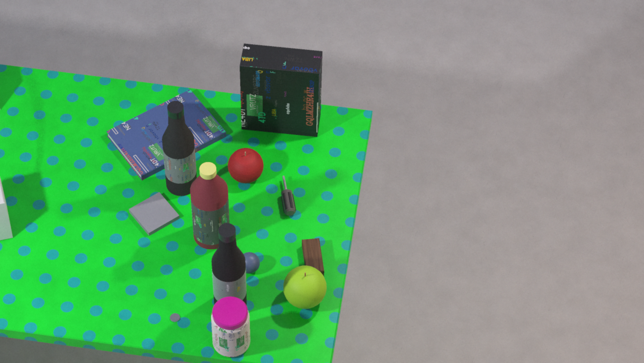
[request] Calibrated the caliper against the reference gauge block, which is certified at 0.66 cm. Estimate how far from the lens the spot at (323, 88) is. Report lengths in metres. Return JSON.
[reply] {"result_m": 4.19}
